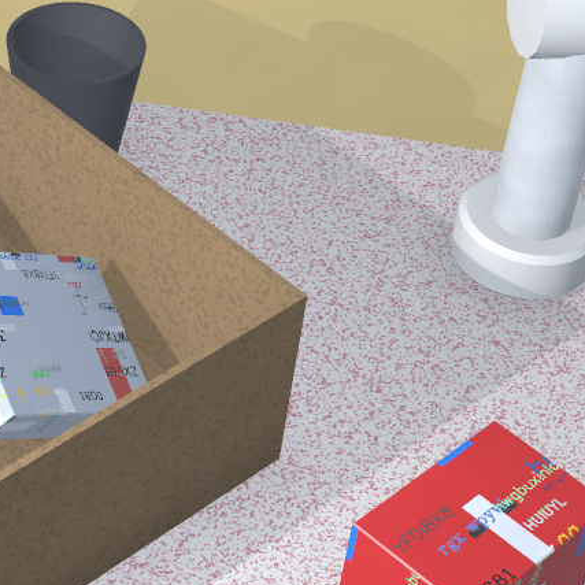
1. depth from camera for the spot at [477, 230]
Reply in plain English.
Roughly 121.4 cm from the viewpoint.
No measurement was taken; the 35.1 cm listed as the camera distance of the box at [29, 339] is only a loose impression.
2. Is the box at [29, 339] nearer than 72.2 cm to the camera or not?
no
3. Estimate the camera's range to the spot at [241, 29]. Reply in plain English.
Somewhere near 154.1 cm.
